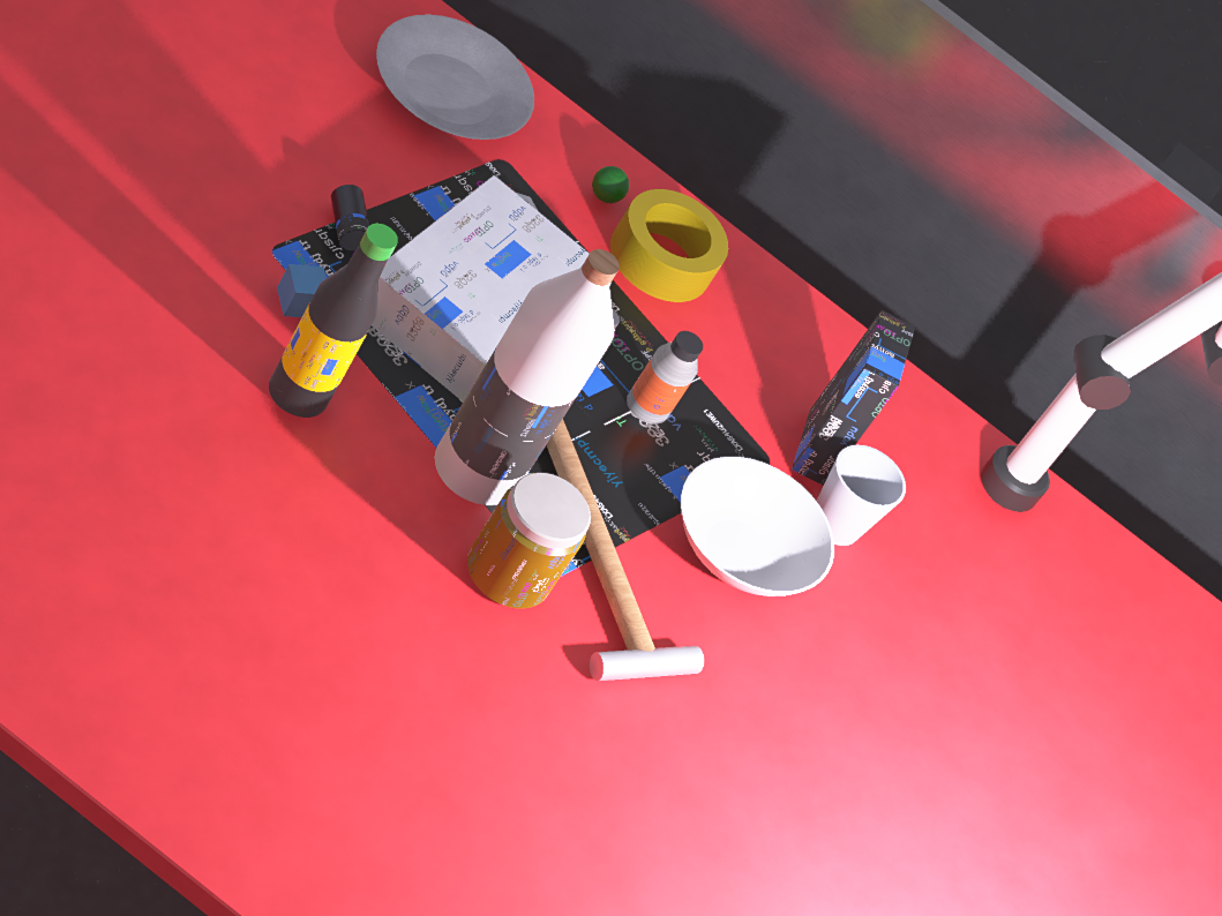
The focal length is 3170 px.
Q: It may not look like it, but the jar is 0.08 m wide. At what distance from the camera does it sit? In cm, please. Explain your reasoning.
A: True size = 8.0 cm (given)
Edge pixels: (491, 515), (567, 565)
Size in the image = √((567 - 491)² + (565 - 515)²) = 91 px
Distance = focal length × true size / size in the image = 3170 × 8.0 / 91 = 278.7 cm
